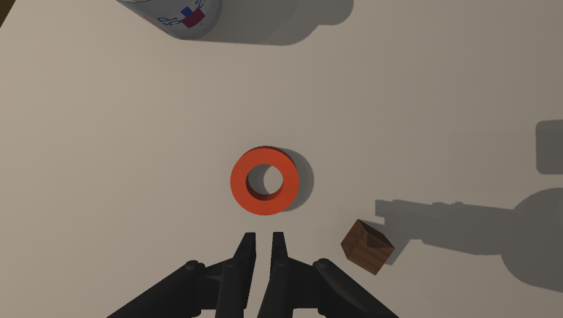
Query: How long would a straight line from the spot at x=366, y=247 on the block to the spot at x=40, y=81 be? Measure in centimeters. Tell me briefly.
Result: Somewhere around 31.2 centimeters.
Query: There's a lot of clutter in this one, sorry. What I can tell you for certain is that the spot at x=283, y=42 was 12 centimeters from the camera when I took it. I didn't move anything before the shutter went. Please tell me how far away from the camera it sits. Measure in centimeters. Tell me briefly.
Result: The answer is 12 centimeters.
